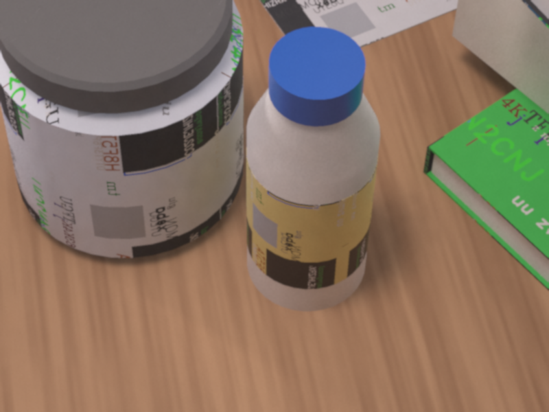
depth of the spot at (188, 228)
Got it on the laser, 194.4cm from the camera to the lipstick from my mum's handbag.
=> 53.5cm
